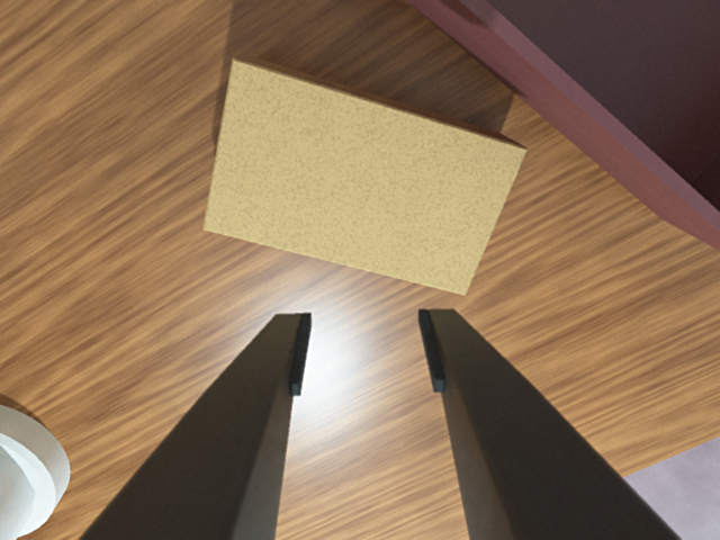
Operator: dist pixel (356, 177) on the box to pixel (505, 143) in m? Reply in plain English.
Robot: That's roughly 0.059 m.
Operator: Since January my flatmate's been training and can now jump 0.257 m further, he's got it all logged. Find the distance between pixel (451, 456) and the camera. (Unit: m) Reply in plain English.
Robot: Roughly 0.306 m from the viewpoint.
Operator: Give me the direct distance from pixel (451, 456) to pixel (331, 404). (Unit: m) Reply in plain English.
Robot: I get 0.084 m.
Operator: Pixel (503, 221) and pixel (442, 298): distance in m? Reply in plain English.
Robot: It's about 0.05 m.
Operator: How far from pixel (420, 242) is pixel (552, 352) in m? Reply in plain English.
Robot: They're about 0.122 m apart.
